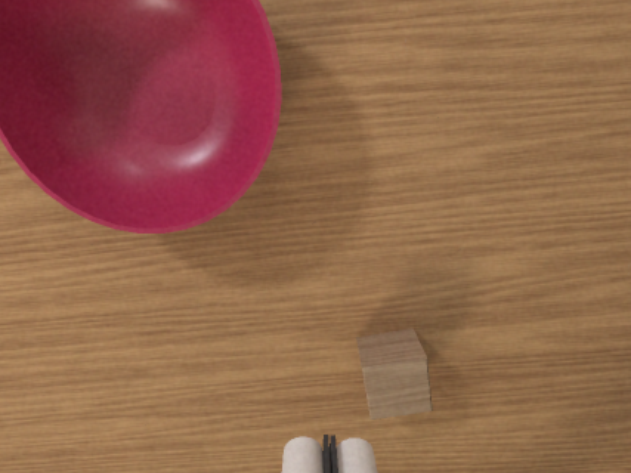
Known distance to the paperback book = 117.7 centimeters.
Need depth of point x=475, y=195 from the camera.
27.6 centimeters
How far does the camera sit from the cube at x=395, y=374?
26.1 centimeters
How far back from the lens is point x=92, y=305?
29.8 centimeters
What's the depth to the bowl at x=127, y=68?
25.4 centimeters
